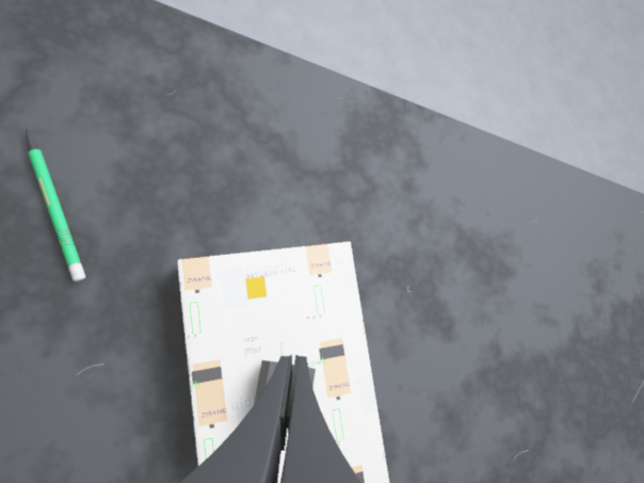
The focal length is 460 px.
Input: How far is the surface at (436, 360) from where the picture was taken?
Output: 38.9cm
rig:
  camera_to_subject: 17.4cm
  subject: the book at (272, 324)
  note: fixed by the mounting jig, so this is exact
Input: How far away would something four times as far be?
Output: 69.6cm
